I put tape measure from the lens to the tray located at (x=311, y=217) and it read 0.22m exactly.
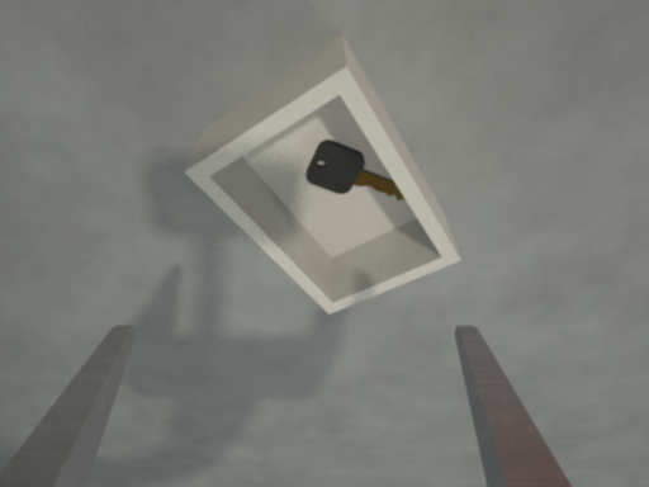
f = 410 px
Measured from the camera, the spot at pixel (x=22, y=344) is 0.302m away.
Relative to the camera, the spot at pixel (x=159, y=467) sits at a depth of 0.462m.
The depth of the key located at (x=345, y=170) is 0.196m.
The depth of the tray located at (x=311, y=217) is 0.22m.
